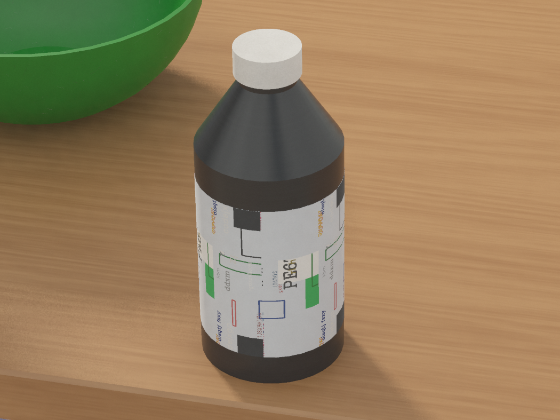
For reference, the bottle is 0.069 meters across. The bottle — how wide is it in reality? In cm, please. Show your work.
True size = 6.9 cm (your figure)
Answer: 6.9 cm
